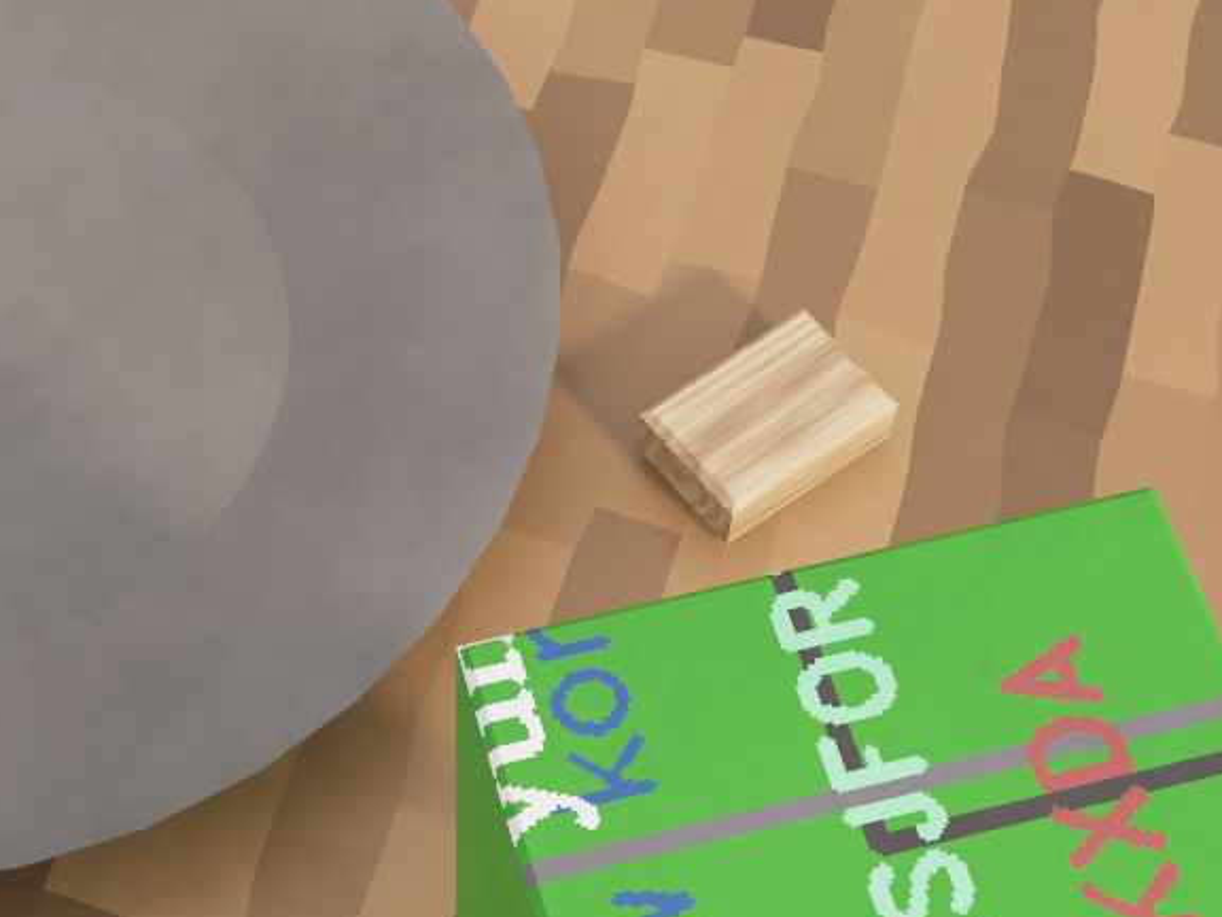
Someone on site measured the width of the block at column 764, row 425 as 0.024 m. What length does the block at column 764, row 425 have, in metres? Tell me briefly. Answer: 0.035 m end to end.
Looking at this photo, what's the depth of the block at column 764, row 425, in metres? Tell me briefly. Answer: Depth: 0.383 m.
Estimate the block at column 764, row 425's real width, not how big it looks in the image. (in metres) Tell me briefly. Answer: 0.024 m wide.
